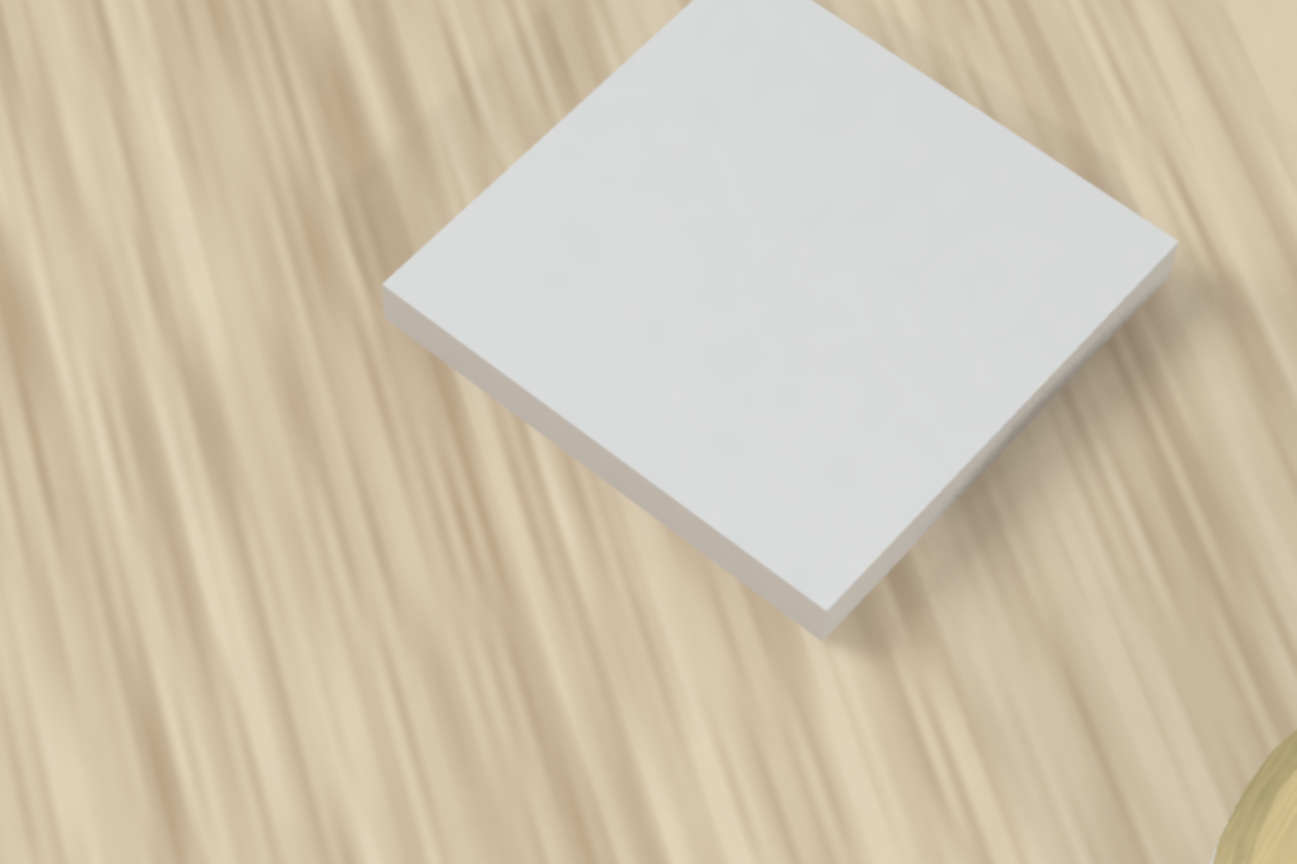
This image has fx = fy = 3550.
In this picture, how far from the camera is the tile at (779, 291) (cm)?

49.8 cm

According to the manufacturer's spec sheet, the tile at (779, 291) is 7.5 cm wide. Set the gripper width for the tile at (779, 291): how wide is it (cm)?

7.5 cm

